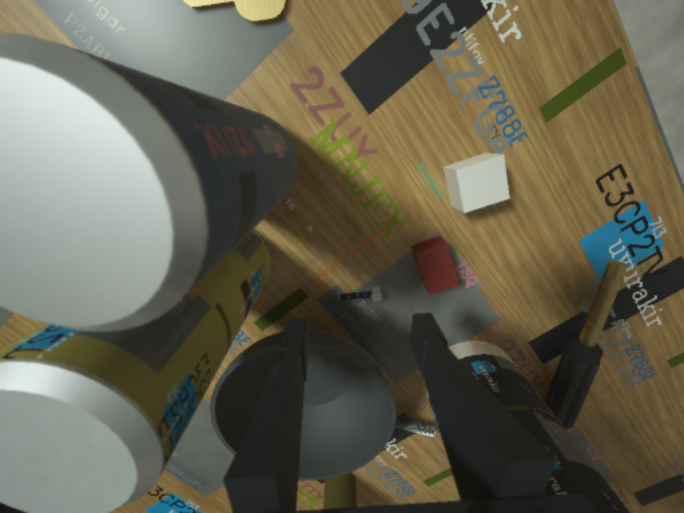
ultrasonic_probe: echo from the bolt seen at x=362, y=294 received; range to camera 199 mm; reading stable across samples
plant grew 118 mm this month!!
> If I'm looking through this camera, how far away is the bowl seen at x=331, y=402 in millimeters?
That's 235 mm.
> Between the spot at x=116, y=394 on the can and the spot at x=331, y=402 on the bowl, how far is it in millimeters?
It comes to 190 mm.
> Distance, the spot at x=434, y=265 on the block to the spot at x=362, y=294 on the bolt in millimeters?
50 mm
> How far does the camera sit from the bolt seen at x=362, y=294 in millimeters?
The answer is 199 mm.
